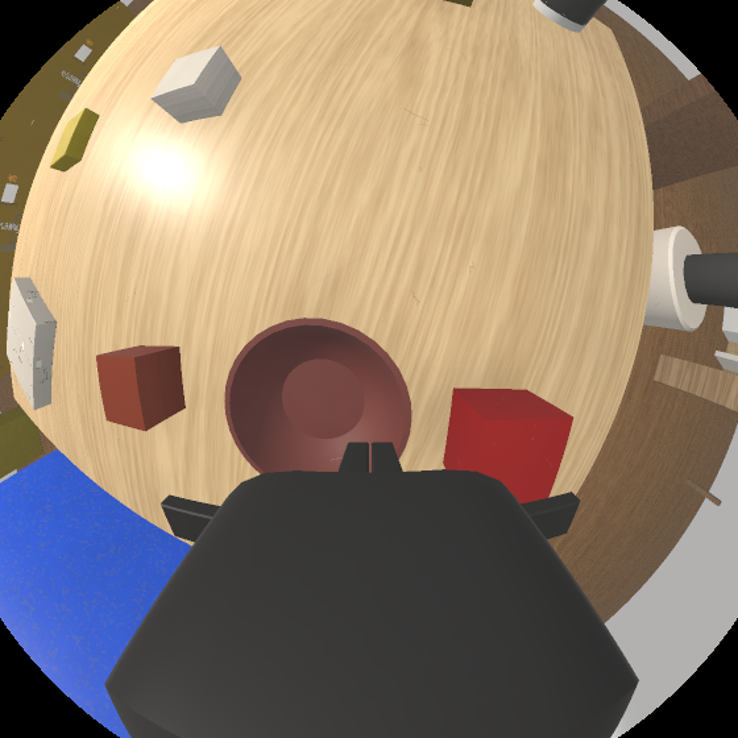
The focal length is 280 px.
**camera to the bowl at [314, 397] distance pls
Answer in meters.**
Approx. 0.146 metres

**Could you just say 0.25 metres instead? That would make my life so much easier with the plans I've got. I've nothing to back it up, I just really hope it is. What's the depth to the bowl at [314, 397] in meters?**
Approx. 0.146 metres

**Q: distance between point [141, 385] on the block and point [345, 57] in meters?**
Approx. 0.246 metres

